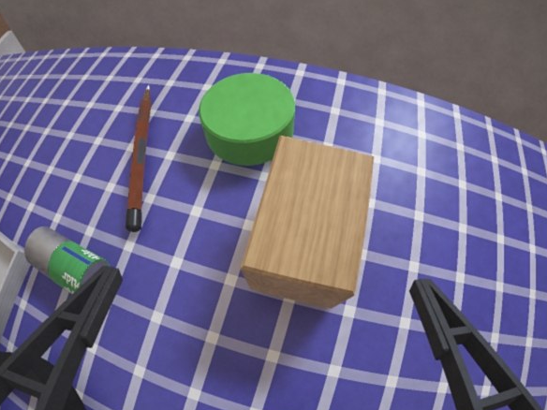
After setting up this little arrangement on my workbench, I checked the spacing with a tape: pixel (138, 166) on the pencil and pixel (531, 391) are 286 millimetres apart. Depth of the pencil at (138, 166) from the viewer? Depth: 175 millimetres.
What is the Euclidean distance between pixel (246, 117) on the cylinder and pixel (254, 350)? 124 millimetres
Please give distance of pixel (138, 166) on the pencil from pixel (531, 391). You said it's 286 millimetres.
